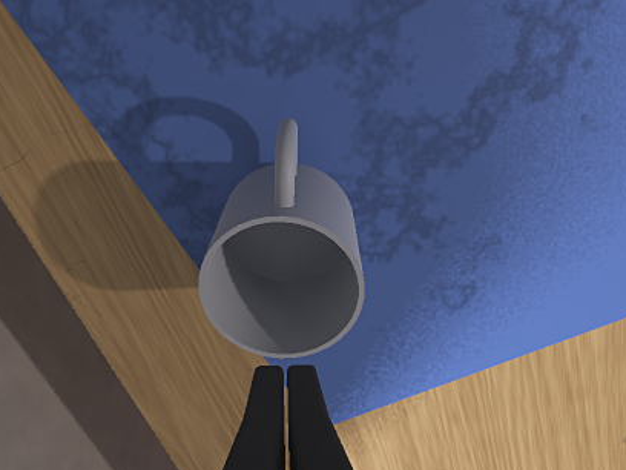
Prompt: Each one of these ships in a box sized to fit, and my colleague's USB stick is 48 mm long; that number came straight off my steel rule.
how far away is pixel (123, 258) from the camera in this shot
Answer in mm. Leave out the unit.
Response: 351

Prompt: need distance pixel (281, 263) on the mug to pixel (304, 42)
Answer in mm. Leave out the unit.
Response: 138

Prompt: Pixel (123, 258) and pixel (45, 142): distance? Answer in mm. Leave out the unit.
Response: 89

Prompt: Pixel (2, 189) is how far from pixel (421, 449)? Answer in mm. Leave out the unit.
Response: 381

